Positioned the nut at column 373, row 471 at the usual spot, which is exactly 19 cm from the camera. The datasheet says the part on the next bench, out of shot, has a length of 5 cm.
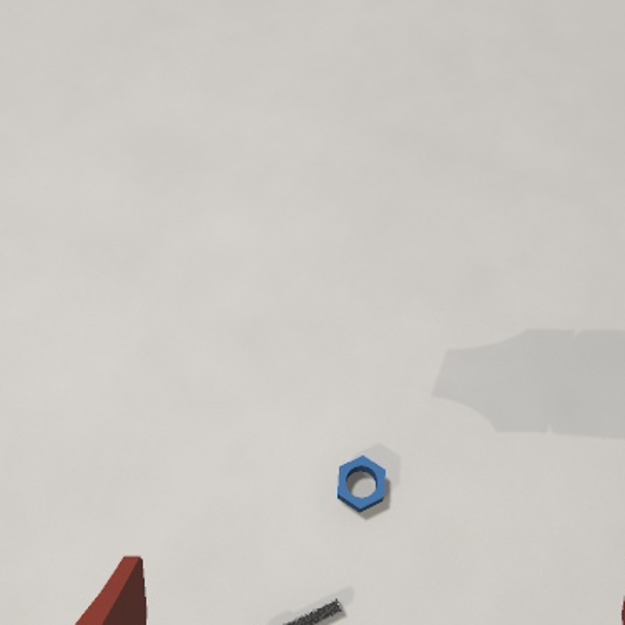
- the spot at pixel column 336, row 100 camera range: 27.4 cm.
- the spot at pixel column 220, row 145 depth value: 26.4 cm.
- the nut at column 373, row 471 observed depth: 19 cm.
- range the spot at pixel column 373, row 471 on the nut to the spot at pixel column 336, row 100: 16.4 cm.
